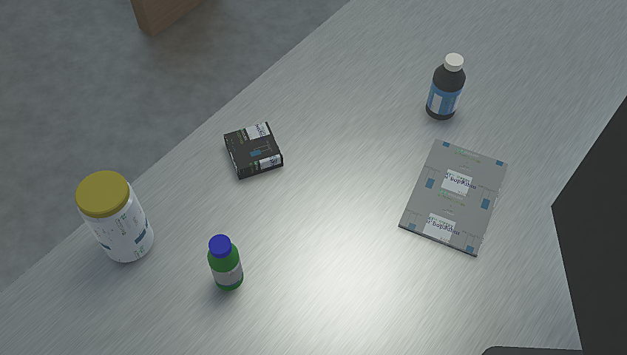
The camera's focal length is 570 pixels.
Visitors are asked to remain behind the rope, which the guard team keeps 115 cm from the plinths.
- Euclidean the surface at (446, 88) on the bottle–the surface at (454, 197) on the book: 19 cm.
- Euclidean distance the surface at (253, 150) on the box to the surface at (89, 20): 164 cm.
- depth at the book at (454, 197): 92 cm.
